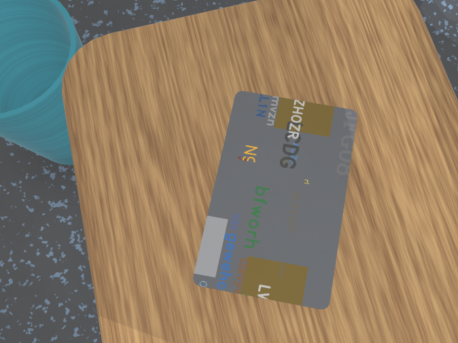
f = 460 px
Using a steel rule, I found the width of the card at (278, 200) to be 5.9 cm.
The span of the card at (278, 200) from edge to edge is 5.9 cm.
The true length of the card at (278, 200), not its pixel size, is 9.4 cm.
